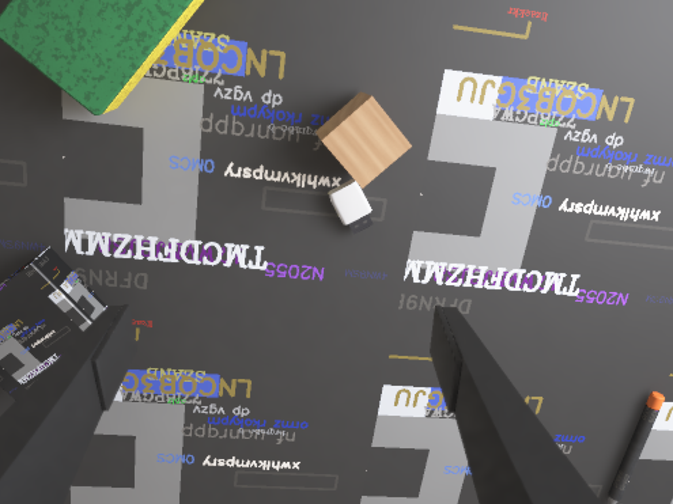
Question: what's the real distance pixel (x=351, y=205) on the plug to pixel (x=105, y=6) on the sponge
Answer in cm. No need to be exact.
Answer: 17

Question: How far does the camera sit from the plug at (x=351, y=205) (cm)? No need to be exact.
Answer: 34

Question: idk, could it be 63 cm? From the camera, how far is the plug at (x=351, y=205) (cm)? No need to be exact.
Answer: 34

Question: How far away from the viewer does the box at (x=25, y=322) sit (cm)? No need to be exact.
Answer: 32

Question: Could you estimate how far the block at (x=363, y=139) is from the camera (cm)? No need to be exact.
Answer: 30

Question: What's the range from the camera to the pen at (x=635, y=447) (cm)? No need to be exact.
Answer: 44

